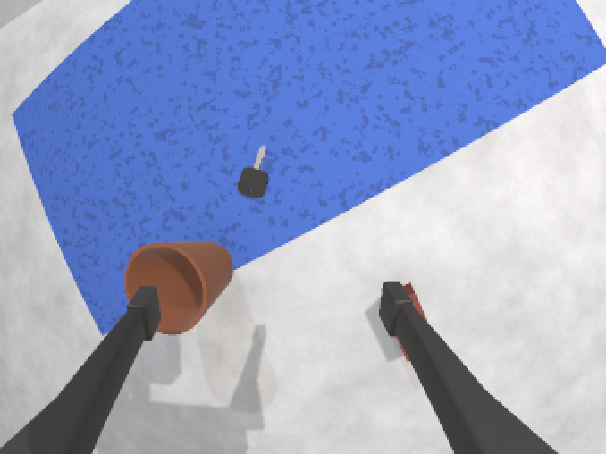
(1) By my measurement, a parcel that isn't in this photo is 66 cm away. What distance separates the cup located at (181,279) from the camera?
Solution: 37.1 cm
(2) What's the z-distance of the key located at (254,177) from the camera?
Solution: 36.2 cm
